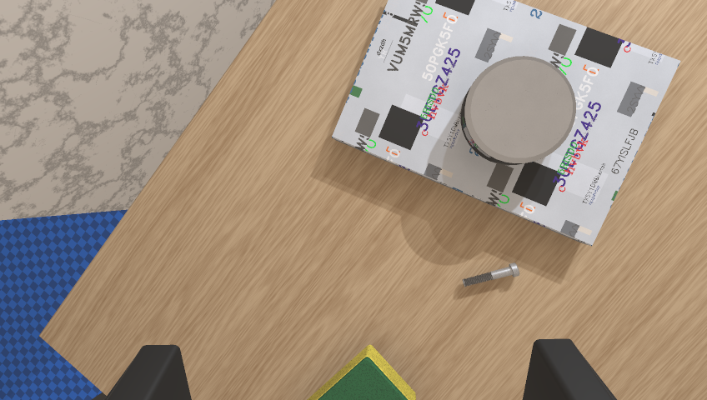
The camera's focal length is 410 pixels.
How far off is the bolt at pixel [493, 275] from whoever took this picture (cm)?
37.6 cm
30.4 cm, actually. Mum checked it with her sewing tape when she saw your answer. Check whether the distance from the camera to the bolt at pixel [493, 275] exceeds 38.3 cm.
no
